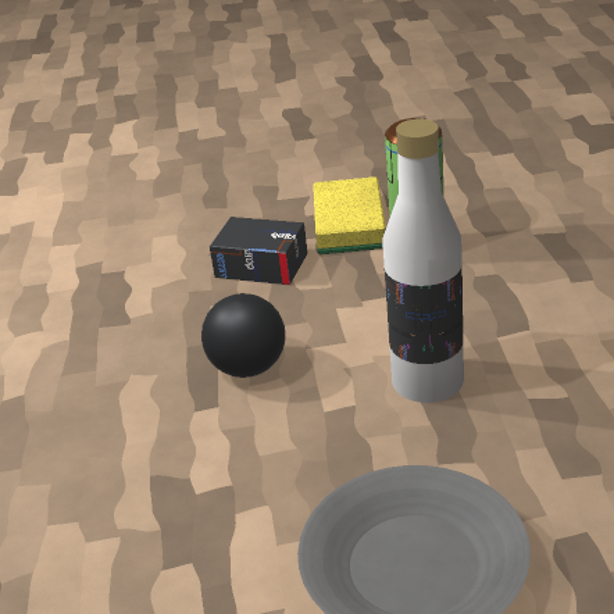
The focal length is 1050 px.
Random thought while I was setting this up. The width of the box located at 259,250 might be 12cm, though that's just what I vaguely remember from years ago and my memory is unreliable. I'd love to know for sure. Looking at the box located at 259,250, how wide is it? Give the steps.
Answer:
Distance ≈ 102.5 cm
Edges: (256, 280), (261, 219)
Size in pixels = √((261 − 256)² + (280 − 219)²) = 61 px
Physical size = distance × size in pixels ÷ focal length = 102.5 × 61 ÷ 1050 = 6.0 cm
